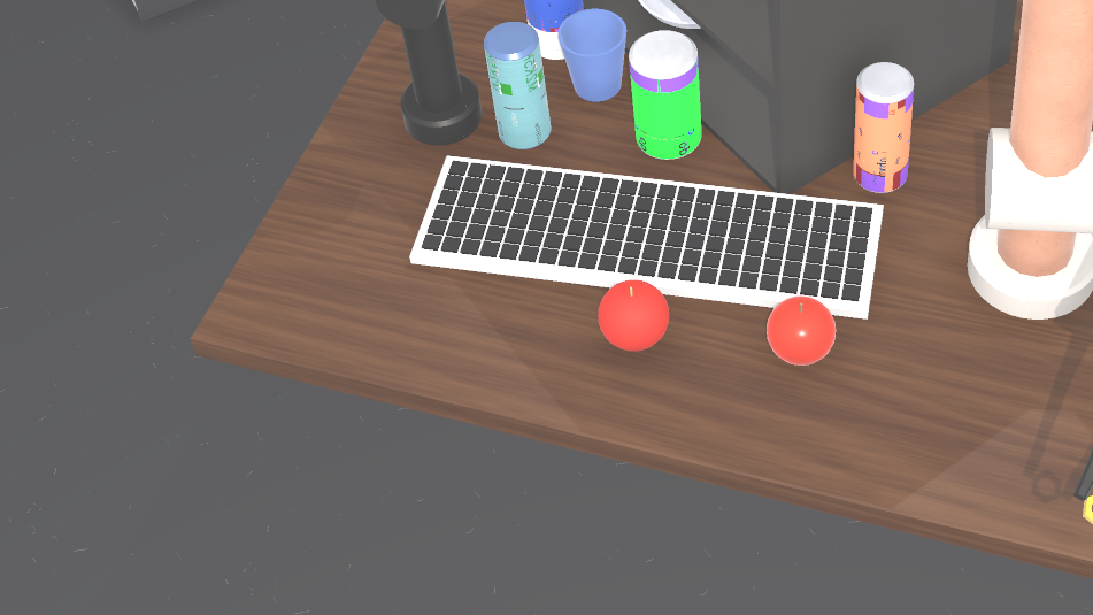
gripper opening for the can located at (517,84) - 5 centimetres.
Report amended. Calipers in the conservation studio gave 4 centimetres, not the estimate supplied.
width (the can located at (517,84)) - 4 centimetres.
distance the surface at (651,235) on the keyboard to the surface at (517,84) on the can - 15 centimetres.
